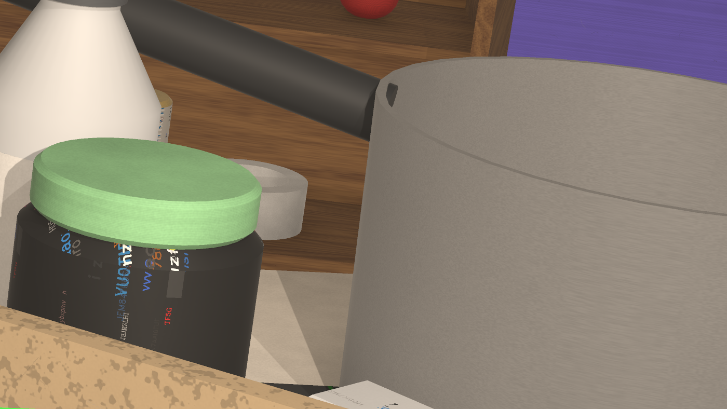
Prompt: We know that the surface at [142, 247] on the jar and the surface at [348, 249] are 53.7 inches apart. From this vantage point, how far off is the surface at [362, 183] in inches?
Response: 81.6 inches

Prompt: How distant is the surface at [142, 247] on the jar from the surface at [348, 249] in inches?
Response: 53.7 inches

